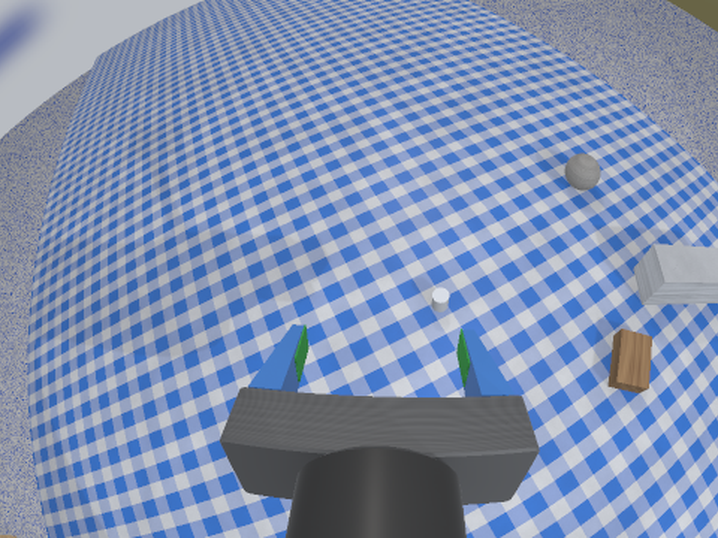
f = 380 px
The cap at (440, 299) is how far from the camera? About 29.5 cm
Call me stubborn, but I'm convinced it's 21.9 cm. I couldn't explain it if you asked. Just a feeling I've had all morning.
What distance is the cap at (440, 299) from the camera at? About 29.5 cm
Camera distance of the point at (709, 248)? About 24.5 cm
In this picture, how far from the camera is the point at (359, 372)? About 29.4 cm
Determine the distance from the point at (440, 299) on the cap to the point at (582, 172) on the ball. About 20.1 cm
